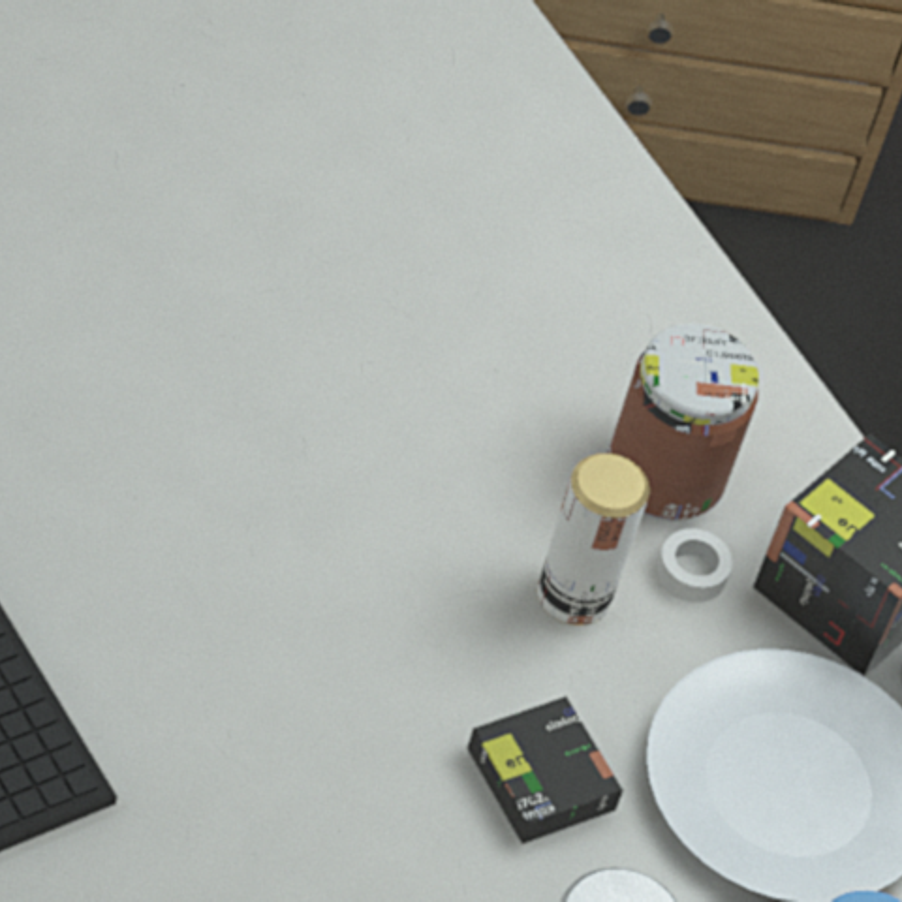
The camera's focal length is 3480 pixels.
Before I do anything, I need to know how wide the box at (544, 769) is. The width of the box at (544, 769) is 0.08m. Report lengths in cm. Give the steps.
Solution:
Physical size = 8.0 cm, as given
No estimate is needed, so the answer is 8.0 cm.
